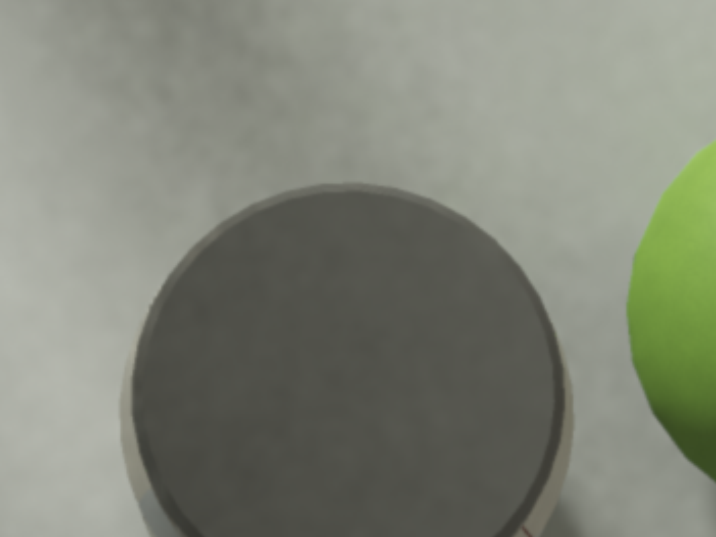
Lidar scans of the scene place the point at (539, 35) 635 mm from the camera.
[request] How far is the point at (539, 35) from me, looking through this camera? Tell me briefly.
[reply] Along the camera's viewing axis, the point at (539, 35) is 635 mm out.
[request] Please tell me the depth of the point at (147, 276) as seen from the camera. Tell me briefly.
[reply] The point at (147, 276) has a depth from the camera of 620 mm.
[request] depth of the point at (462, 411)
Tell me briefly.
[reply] Seen from the camera, the point at (462, 411) lies at a depth of 499 mm.
